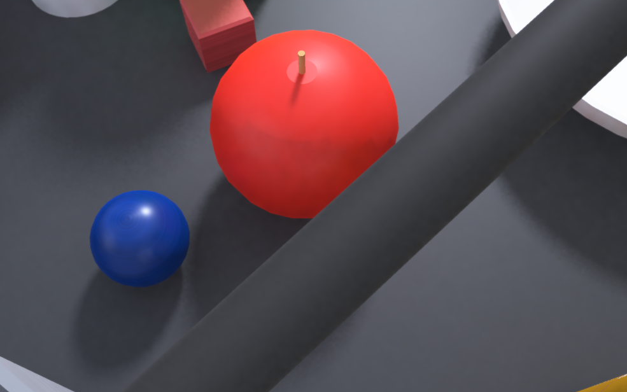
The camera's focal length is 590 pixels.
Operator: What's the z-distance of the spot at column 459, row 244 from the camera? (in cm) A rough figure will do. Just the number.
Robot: 26
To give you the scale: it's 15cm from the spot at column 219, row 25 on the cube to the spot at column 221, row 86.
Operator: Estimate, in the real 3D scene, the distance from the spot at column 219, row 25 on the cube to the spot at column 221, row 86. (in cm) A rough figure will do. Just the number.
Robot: 15
